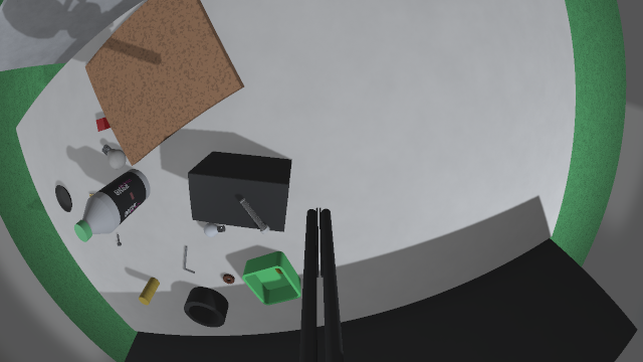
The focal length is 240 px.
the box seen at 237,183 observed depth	27.9 centimeters
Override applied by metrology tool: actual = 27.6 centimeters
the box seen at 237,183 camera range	27.6 centimeters
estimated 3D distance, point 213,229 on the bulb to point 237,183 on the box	16.2 centimeters
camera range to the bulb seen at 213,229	38.5 centimeters
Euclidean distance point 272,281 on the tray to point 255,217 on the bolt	24.2 centimeters
